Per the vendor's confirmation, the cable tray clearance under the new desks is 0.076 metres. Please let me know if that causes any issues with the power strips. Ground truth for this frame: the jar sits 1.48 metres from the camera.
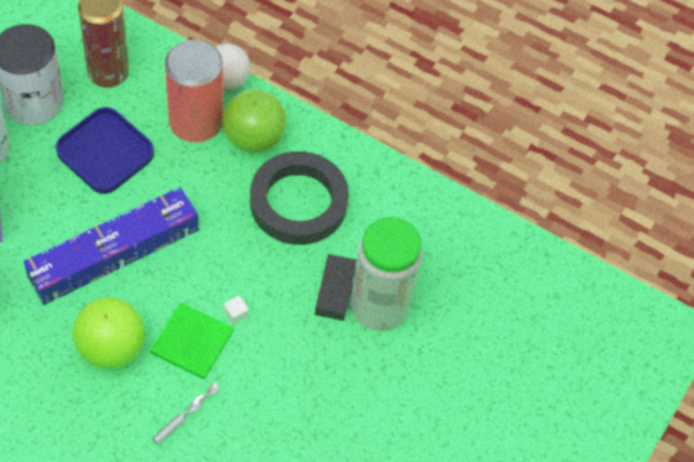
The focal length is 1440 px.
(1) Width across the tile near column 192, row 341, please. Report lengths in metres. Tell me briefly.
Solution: 0.07 metres
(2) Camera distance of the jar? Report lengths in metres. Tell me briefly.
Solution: 1.48 metres.
